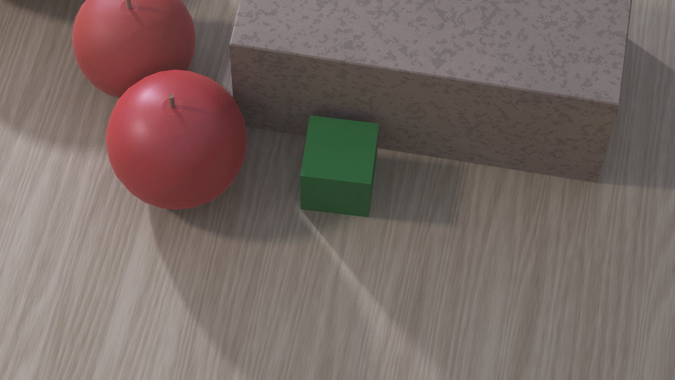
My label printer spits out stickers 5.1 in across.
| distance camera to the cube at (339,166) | 38.3 in |
